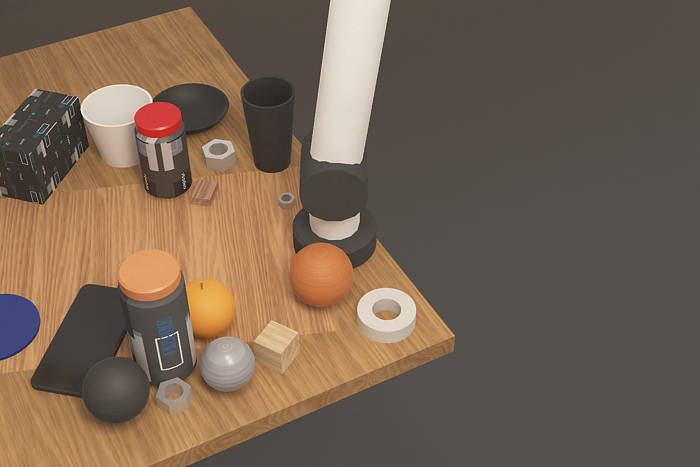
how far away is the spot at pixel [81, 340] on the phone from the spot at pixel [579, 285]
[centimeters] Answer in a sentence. The distance is about 136.8 cm.
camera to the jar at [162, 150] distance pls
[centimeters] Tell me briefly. 124 cm.
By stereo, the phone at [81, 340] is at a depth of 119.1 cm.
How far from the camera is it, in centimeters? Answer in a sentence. It's 119.1 cm.
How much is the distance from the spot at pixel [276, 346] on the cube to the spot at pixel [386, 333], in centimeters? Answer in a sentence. I get 13.1 cm.
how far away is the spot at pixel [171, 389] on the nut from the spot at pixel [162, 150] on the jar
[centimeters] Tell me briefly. Straight line: 33.2 cm.
